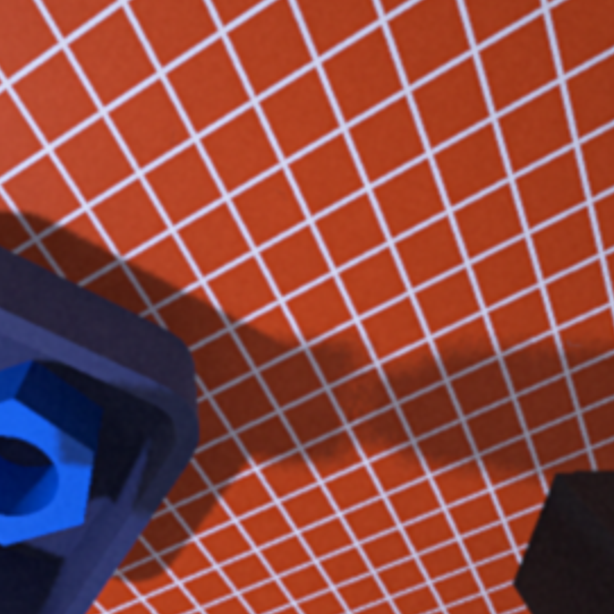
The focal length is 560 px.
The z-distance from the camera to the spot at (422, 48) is 5.1 in.
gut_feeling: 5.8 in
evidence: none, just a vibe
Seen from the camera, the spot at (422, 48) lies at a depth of 5.1 in.
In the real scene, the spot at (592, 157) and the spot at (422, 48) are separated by 1.8 in, point to point.
